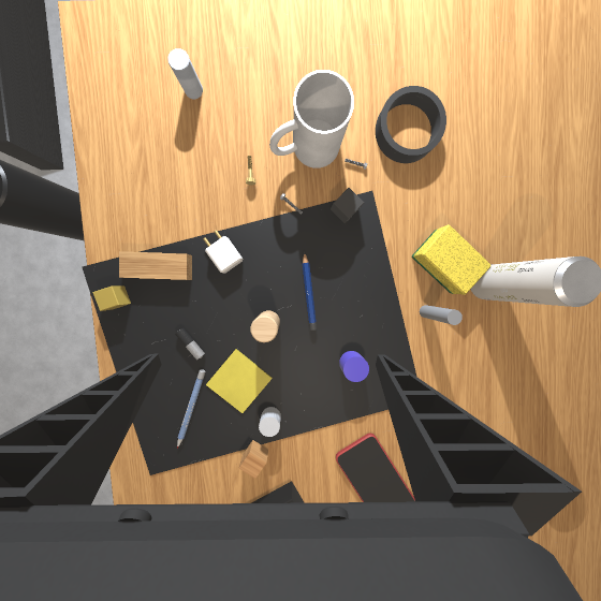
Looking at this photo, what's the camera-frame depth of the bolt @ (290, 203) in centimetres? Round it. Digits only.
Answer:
37
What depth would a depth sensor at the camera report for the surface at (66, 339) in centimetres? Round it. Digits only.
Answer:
116
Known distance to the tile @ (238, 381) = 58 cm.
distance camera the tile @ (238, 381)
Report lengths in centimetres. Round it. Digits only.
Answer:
58
